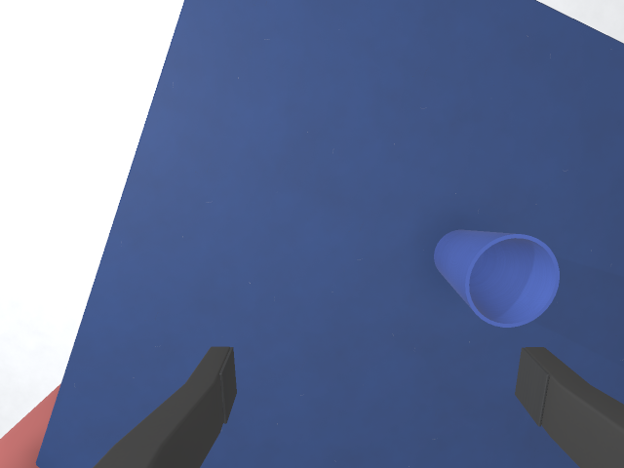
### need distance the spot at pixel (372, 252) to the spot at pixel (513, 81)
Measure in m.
0.203 meters

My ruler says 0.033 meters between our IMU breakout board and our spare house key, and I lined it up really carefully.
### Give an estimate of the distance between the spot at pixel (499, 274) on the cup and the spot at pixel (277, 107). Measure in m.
0.252 meters

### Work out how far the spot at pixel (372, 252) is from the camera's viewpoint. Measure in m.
0.363 meters

